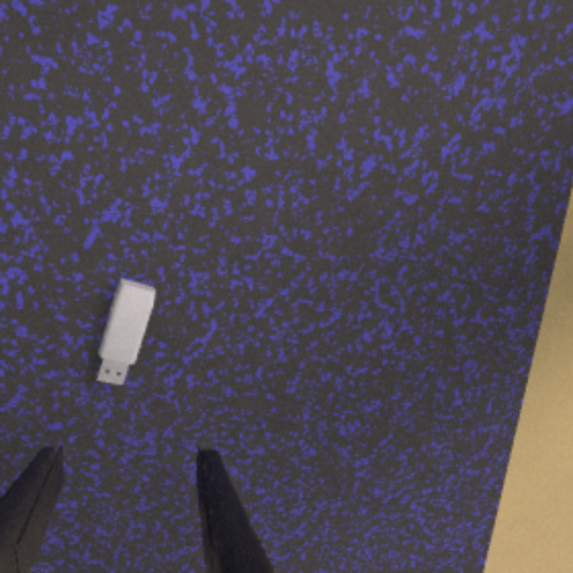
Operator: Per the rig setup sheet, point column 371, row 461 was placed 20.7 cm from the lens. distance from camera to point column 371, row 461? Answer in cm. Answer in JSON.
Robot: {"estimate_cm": 20.7}
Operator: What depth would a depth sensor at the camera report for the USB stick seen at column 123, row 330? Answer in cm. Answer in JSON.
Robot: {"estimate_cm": 13.9}
